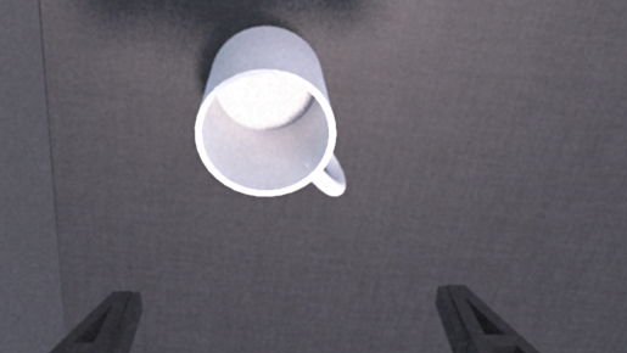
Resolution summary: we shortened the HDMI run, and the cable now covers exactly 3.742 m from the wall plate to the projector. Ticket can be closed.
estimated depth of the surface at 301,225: 0.453 m.
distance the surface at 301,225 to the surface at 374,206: 0.062 m.
